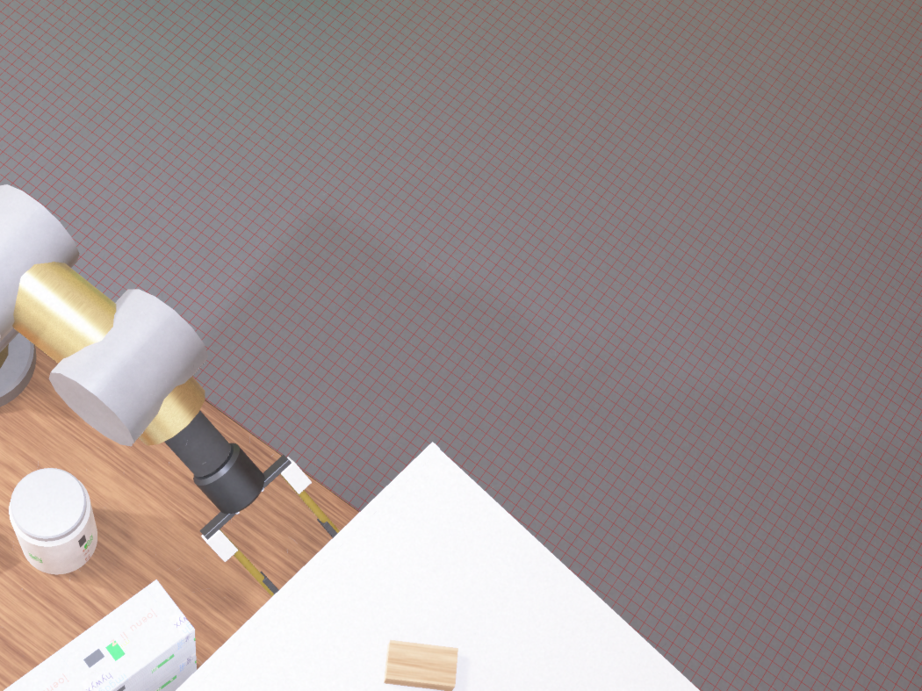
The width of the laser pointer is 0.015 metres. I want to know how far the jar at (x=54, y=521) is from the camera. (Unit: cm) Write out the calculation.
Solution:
Actual span ≈ 8.4 cm
Opposite edges: (16, 533), (91, 508)
Apparent span = √((91 - 16)² + (533 - 508)²) = 79 px
Focal length ≈ 1490 px
Distance from the camera = focal length · actual span / apparent span = 1490 · 8.4 / 79 = 158.4 cm
